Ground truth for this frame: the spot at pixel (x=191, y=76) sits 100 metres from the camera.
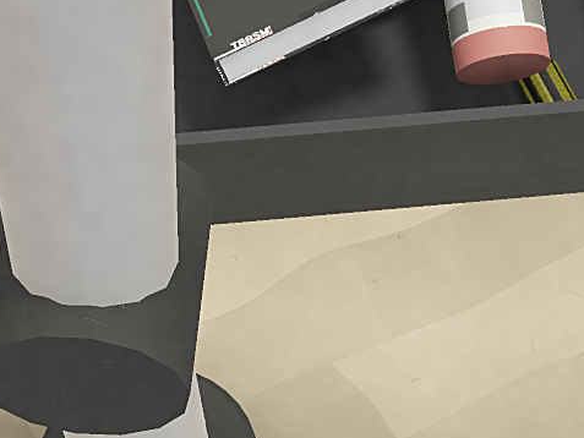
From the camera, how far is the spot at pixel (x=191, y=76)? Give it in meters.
Roughly 0.922 metres. The 100 metres figure must have the wrong number or unit.
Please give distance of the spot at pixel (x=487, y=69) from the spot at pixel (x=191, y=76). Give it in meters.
0.179 metres
